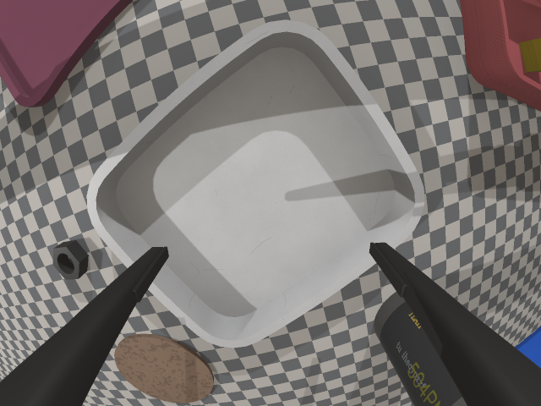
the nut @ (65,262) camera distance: 0.163 m
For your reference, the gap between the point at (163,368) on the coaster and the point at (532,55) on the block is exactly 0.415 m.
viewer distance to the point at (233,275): 0.172 m
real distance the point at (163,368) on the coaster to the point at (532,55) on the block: 0.415 m
